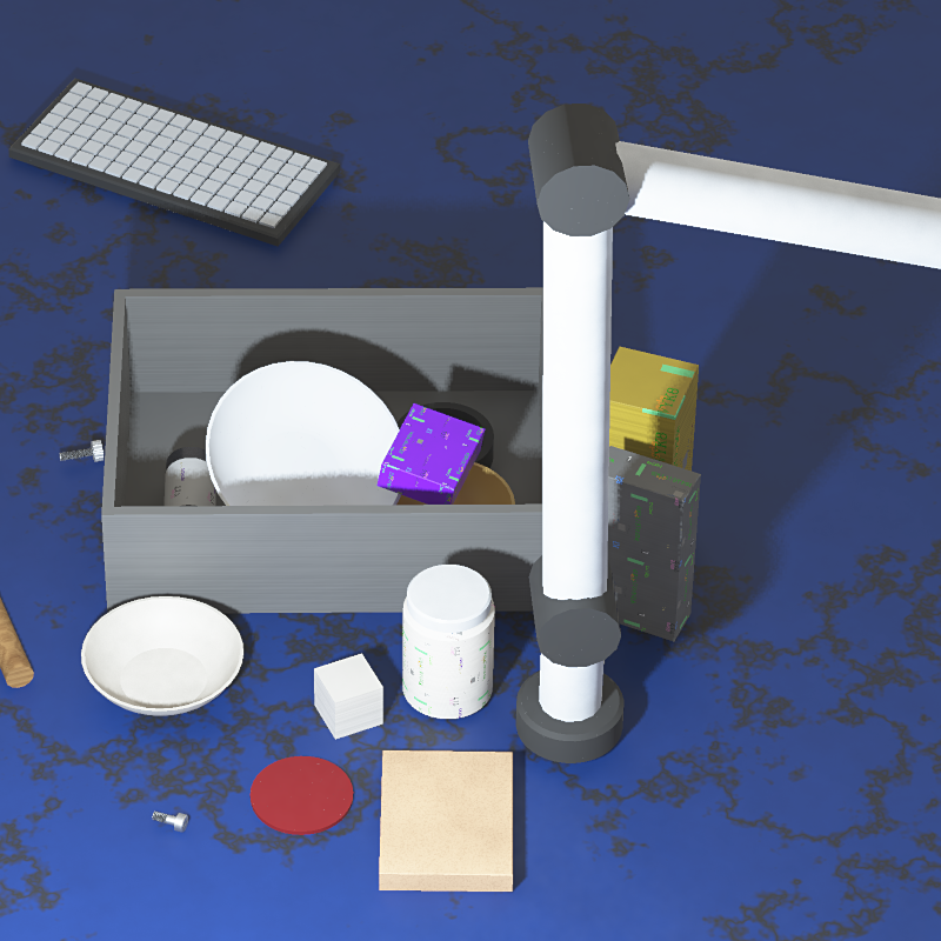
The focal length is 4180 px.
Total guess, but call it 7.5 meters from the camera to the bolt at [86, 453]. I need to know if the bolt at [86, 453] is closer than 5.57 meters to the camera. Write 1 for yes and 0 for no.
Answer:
1
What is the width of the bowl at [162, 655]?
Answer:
0.14 meters
